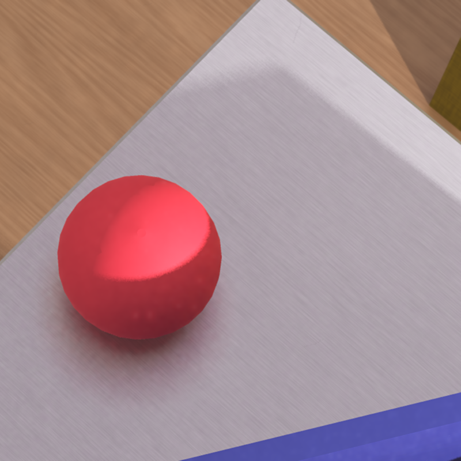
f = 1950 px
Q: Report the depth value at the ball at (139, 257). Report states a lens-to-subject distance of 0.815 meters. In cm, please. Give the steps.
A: Depth ~ 81.5 cm, as given
No estimate is needed, so the answer is 81.5 cm.
